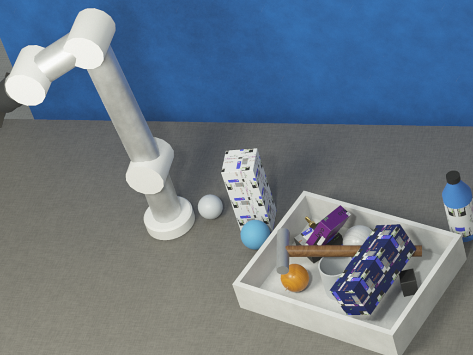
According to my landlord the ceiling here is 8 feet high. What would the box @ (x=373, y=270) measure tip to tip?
roughly 0.7 feet
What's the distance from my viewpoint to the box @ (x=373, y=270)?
roughly 12.6 feet
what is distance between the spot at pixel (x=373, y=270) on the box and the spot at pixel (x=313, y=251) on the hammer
roughly 0.5 feet
